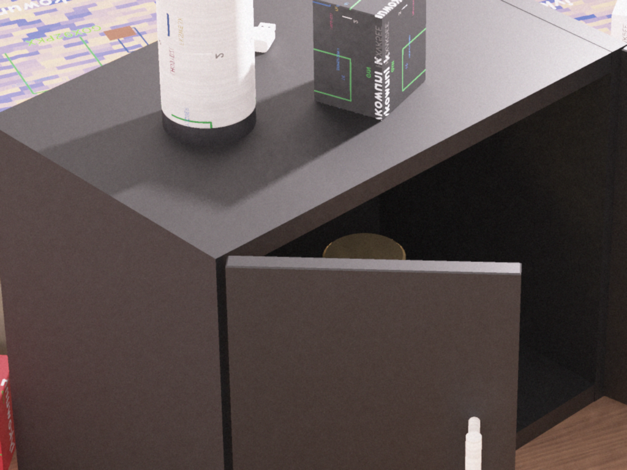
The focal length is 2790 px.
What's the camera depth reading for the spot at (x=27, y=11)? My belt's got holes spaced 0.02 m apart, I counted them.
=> 4.71 m
